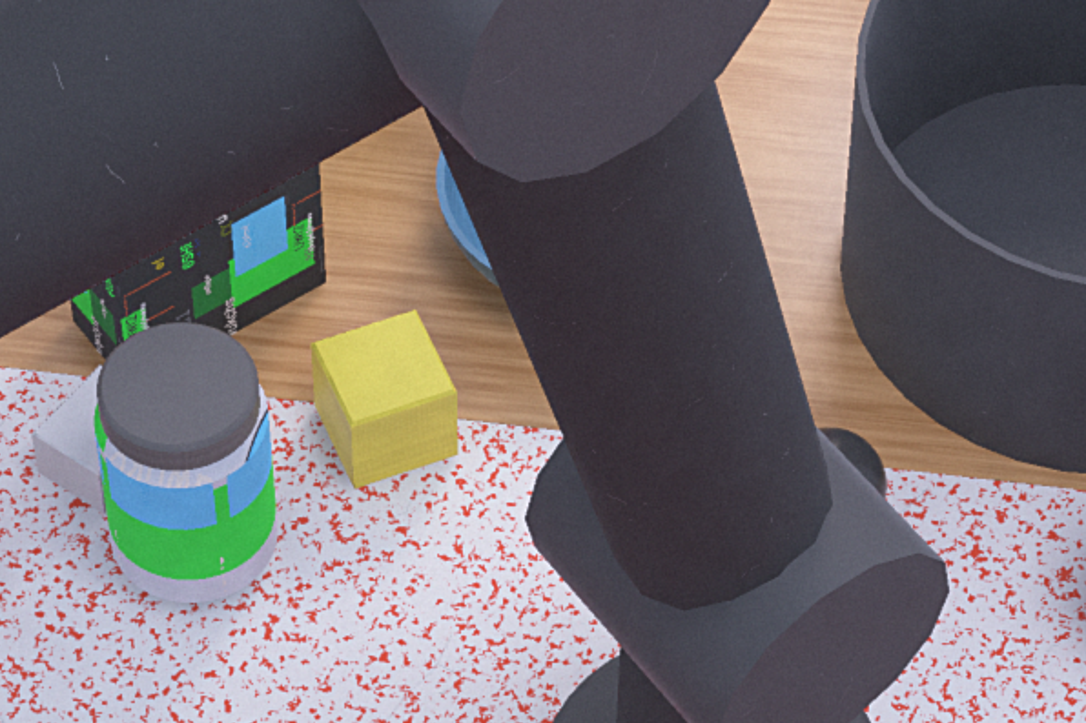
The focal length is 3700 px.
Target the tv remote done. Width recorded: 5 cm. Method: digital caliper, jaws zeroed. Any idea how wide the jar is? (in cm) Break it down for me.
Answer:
Depth ≈ 129.9 cm
Edges: (101, 471), (269, 453)
Span in the image = √((269 - 101)² + (471 - 453)²) = 169 px
Real span = depth · span in the image / focal length = 129.9 · 169 / 3700 = 5.9 cm
